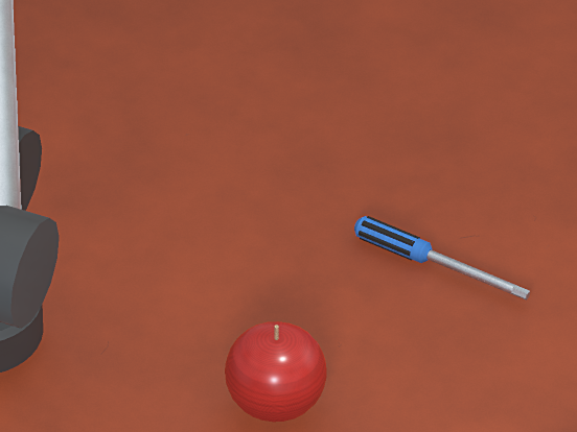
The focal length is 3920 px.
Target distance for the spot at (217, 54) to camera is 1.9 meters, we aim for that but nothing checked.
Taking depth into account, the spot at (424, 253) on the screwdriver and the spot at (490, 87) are 0.2 meters apart.
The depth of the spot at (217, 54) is 2.6 meters.
